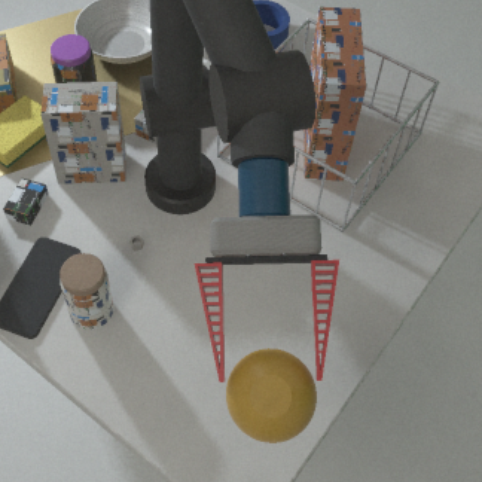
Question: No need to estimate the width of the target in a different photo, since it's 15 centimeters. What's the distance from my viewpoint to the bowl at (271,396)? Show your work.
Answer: True span: about 8.2 cm
Edge pixels: (226, 395), (316, 395)
Span in pixels = 316 - 226 = 90 px
Focal length: about 750 px
Depth = focal length * true span / span in pixels = 750 * 8.2 / 90 = 68.3 cm
